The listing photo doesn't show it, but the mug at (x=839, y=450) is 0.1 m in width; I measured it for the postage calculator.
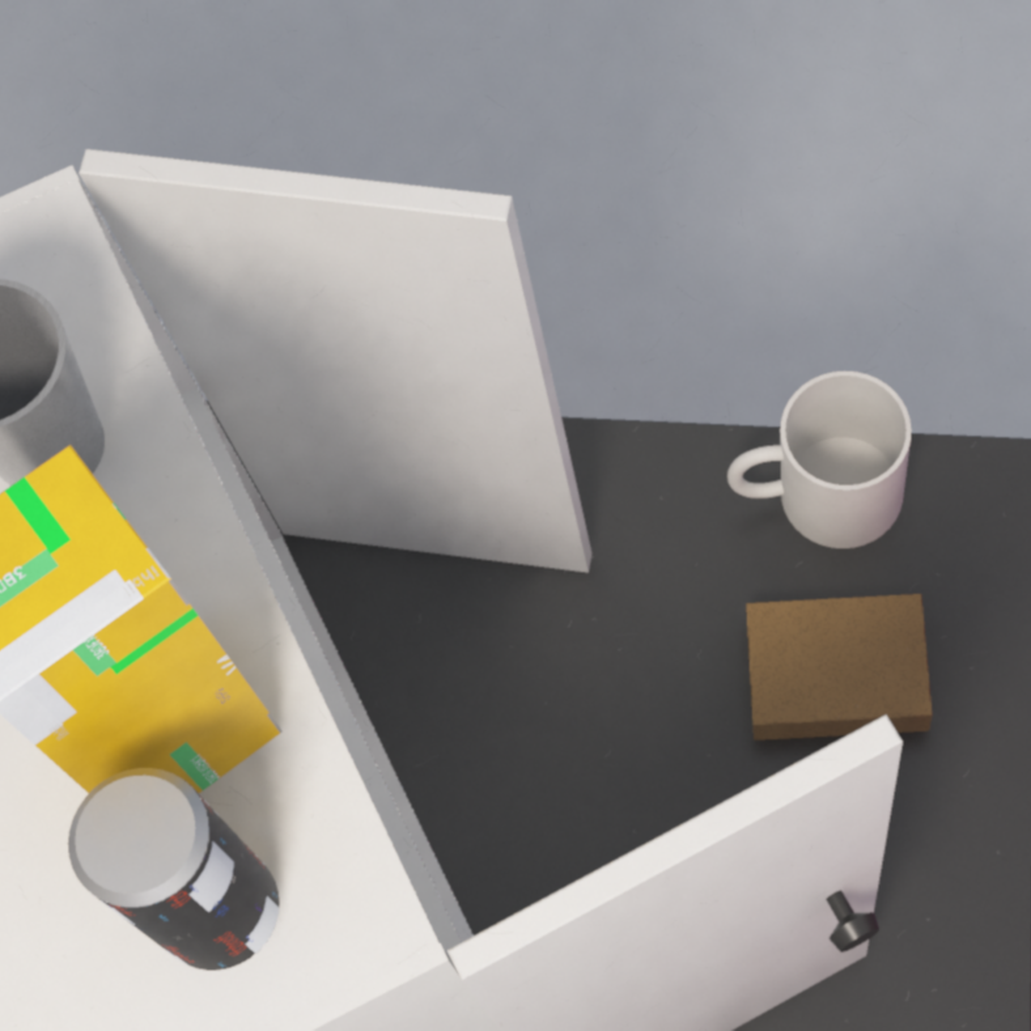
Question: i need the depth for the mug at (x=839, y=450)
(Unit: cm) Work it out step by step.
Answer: Actual size: about 10.0 cm (from the question)
Edge pixels: (781, 418), (902, 496)
Size in pixels = sqrt((902 - 781)^2 + (496 - 418)^2) = 144 px
Focal length: about 2220 px
Depth = focal length * actual size / size in pixels = 2220 * 10.0 / 144 = 154.2 cm
